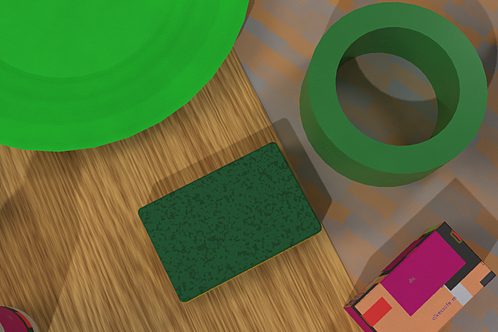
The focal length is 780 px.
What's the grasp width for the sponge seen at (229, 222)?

6.3 cm

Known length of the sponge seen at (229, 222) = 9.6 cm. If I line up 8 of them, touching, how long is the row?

76.8 cm

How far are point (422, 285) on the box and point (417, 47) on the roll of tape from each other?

15.3 cm

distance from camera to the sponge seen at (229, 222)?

47.6 cm

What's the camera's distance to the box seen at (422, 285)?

45 cm

